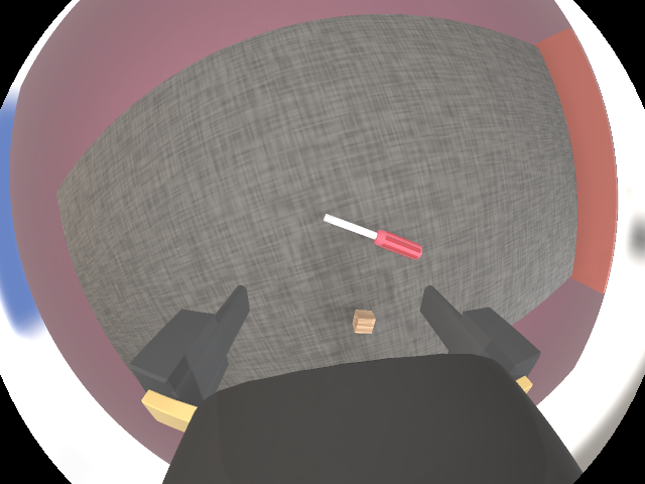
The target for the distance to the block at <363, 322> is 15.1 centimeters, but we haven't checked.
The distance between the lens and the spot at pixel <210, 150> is 24.6 centimeters.
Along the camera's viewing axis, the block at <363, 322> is 28.2 centimeters out.
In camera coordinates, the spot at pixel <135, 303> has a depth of 29.6 centimeters.
